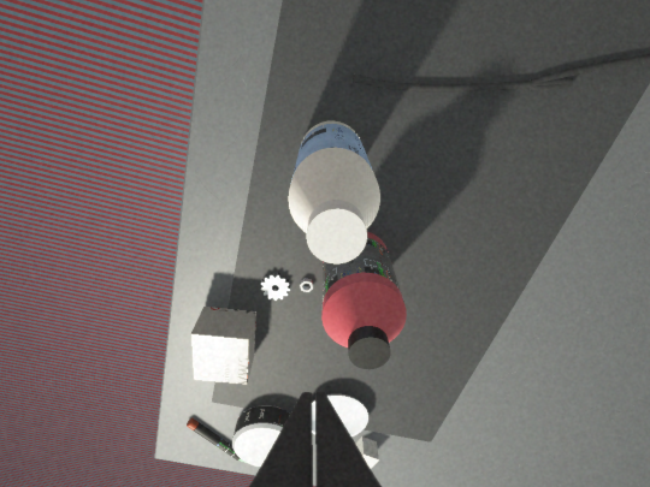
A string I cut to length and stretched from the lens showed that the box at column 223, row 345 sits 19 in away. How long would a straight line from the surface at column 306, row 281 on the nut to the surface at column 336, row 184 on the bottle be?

I get 10.2 in.

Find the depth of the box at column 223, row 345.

The camera is 19 in from the box at column 223, row 345.

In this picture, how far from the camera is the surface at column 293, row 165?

17.5 in from the camera.

